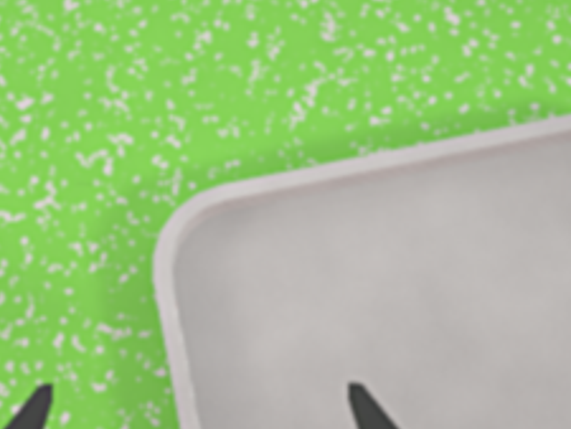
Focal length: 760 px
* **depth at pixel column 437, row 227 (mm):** 239
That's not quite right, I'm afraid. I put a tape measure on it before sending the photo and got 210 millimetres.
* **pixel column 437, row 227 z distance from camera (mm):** 210
